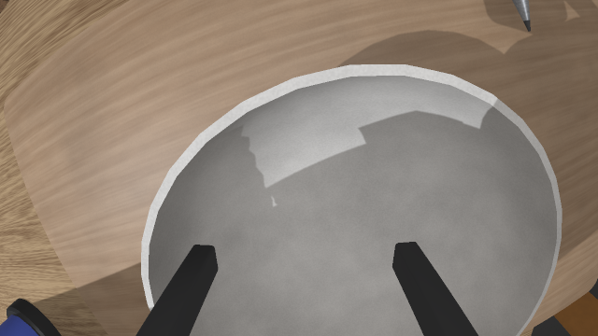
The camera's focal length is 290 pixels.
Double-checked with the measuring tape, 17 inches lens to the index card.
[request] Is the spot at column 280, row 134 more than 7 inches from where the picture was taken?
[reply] nope
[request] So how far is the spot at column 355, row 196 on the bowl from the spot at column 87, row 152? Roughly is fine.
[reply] 6 inches
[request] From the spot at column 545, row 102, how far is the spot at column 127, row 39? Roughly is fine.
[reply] 10 inches
